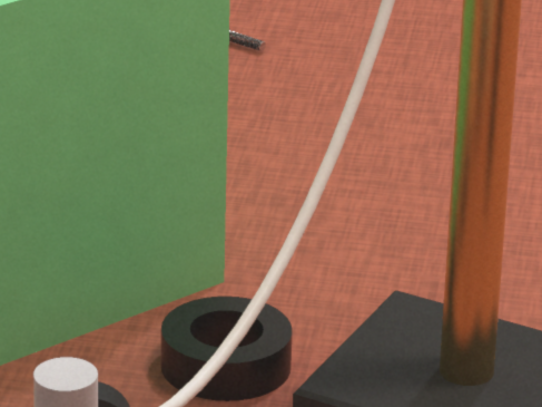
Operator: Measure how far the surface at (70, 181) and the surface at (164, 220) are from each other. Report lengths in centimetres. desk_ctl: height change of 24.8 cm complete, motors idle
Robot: Approximately 6.2 centimetres.
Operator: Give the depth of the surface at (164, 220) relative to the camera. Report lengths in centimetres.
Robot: Approximately 123.8 centimetres.
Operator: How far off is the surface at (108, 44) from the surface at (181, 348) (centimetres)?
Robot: Approximately 13.4 centimetres.
